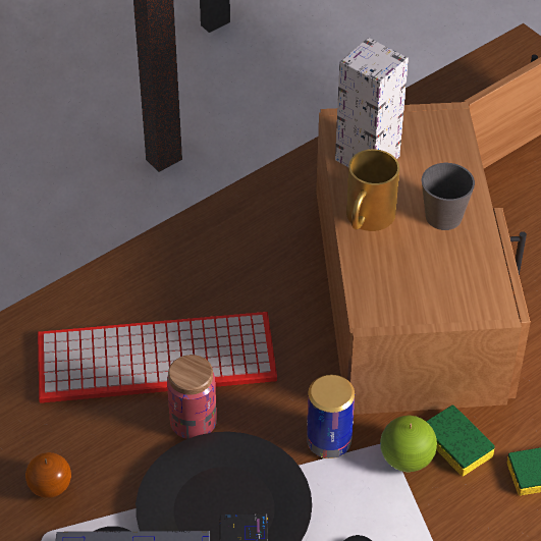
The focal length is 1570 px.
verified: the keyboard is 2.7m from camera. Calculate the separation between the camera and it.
2.7m
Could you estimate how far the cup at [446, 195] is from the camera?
2.7m
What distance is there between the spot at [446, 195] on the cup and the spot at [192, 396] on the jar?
0.6m
